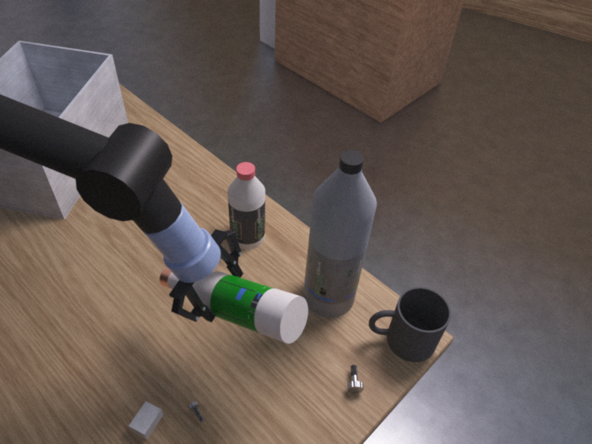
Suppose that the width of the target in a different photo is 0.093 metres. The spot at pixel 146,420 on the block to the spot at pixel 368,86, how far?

~1.892 metres.

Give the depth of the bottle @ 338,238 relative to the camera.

~0.72 metres.

